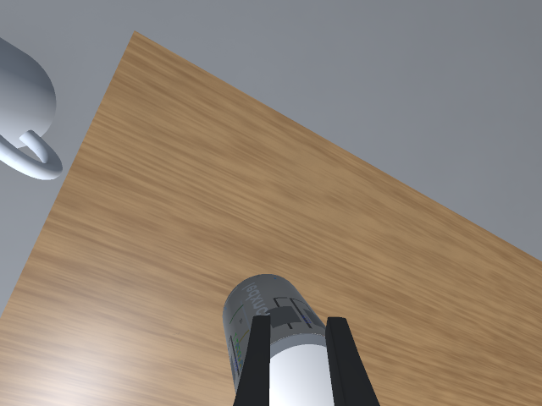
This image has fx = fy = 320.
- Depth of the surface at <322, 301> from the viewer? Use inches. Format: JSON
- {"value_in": 12.2}
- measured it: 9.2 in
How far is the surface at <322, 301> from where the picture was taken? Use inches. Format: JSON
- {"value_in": 9.2}
